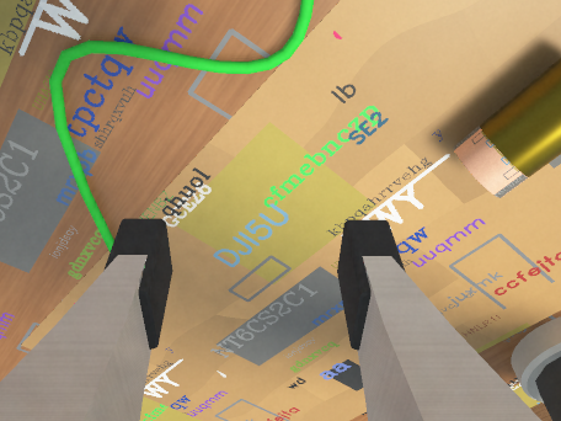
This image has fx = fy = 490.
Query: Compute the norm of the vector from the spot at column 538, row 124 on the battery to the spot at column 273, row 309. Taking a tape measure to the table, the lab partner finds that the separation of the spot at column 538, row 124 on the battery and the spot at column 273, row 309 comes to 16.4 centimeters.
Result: 16.4 centimeters
